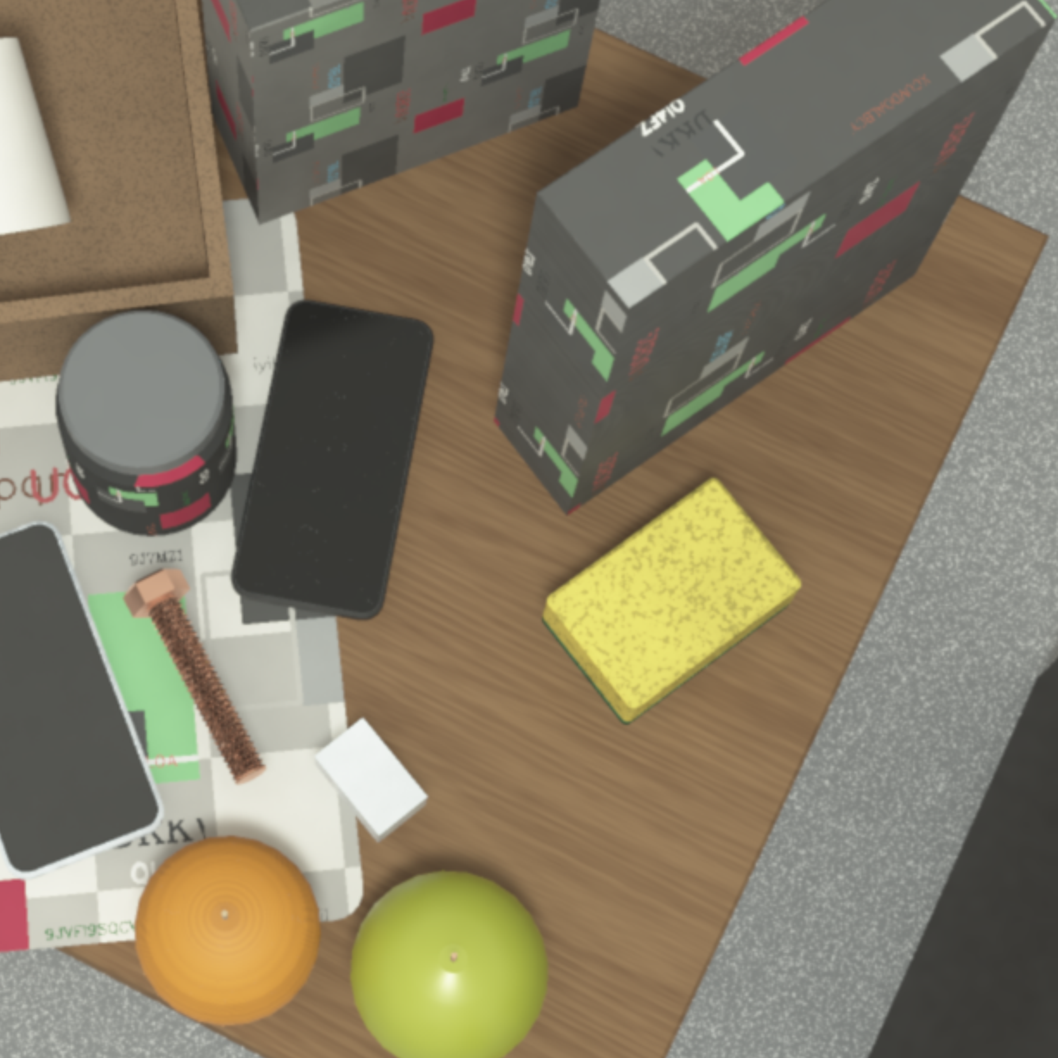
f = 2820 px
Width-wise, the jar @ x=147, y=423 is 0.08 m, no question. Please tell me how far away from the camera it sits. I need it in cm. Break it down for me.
True span = 8.0 cm (your figure)
Endpoints: (62, 444), (231, 402)
Span in pixels = √((231 − 62)² + (444 − 402)²) = 174 px
Distance from the camera = focal length × true span ÷ span in pixels = 2820 × 8.0 ÷ 174 = 129.7 cm
